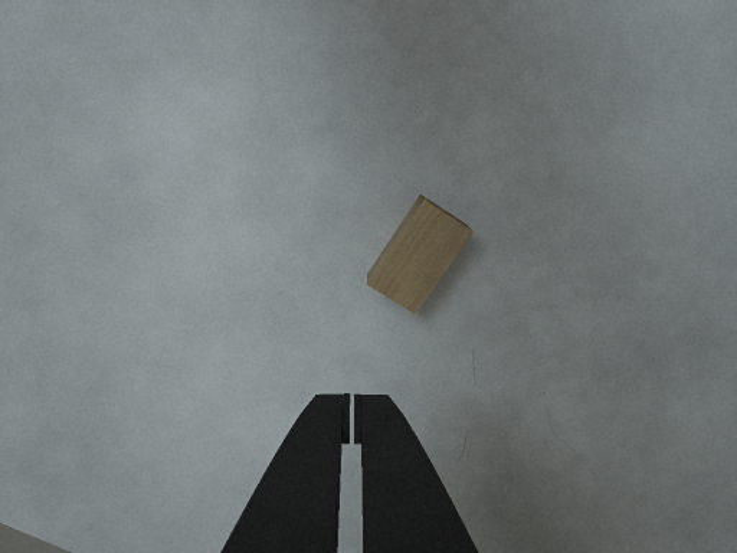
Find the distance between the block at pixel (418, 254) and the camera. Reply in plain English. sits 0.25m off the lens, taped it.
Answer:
The camera is separated from the block at pixel (418, 254) by 0.25m.
